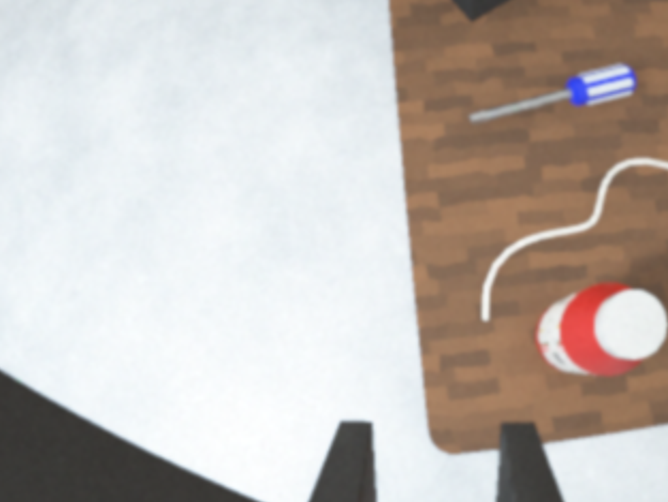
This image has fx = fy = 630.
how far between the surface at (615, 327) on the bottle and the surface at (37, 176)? About 44 cm.
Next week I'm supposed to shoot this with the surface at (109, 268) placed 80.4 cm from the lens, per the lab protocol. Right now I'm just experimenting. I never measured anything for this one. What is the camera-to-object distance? 45.2 cm or so.
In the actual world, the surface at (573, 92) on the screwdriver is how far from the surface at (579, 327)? Estimated: 19 cm.
